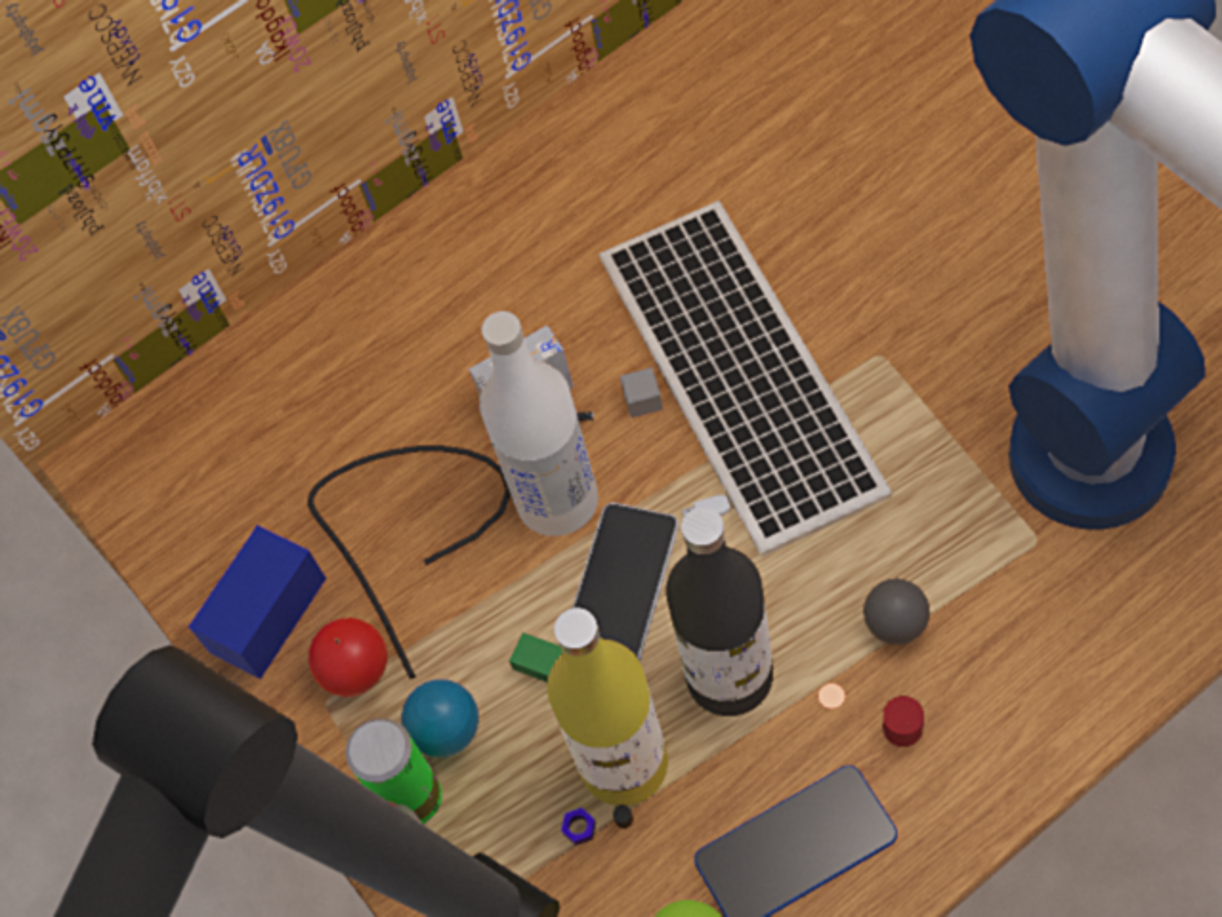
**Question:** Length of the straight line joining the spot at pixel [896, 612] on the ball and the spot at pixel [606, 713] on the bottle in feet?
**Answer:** 1

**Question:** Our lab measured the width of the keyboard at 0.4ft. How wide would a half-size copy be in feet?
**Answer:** 0.2

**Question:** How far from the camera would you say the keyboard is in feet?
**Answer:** 5.6

